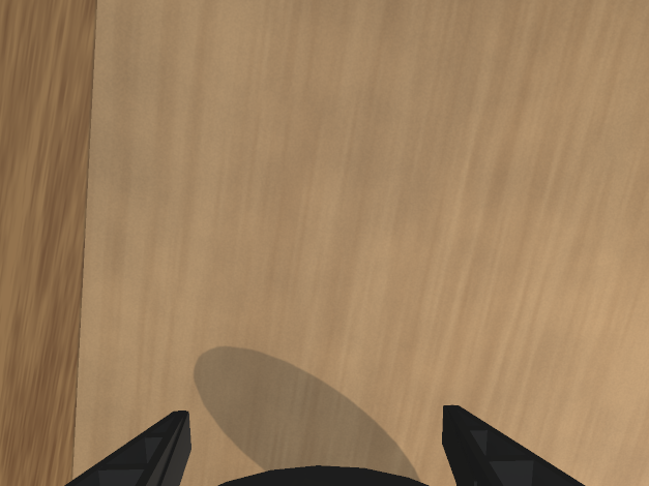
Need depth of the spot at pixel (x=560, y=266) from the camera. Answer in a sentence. In camera coordinates, the spot at pixel (x=560, y=266) has a depth of 0.216 m.
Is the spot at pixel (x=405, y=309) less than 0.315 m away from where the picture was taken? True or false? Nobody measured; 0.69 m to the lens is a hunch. true
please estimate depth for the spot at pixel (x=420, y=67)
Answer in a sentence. The camera sees the spot at pixel (x=420, y=67) at a depth of 0.195 m.
